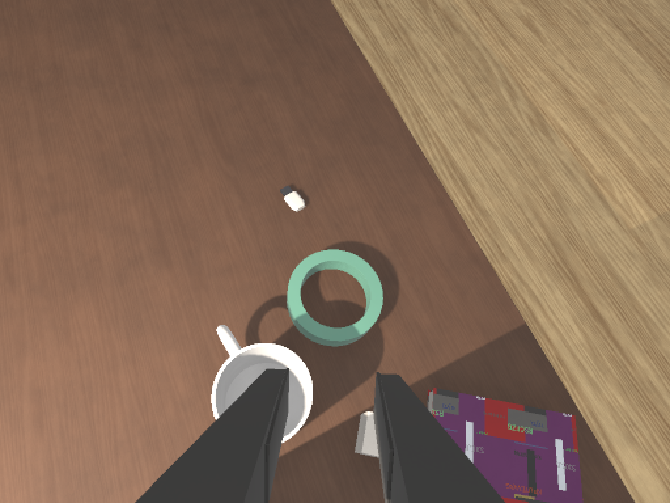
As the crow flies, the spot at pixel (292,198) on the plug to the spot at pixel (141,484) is 12.7 inches.
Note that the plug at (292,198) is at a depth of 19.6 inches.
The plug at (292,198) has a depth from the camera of 19.6 inches.
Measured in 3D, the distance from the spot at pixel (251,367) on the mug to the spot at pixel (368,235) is 8 inches.
